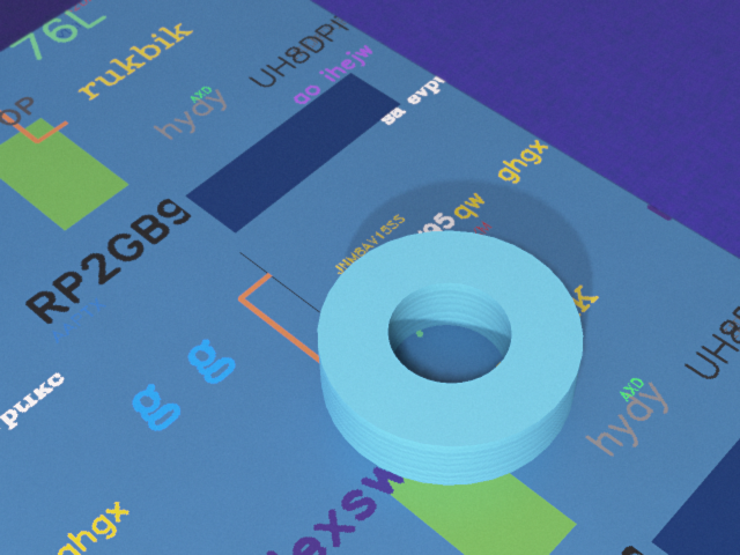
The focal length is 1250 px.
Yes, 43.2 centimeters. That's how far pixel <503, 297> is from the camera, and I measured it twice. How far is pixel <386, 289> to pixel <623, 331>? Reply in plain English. I get 8.9 centimeters.
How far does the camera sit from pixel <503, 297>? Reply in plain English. That's given as 43.2 centimeters.
